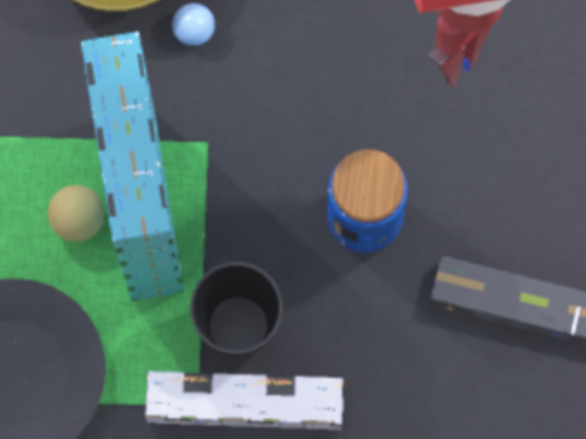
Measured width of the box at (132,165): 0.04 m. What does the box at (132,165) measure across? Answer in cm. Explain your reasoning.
Physical size = 4.0 cm (as stated)
So the width is 4.0 cm.
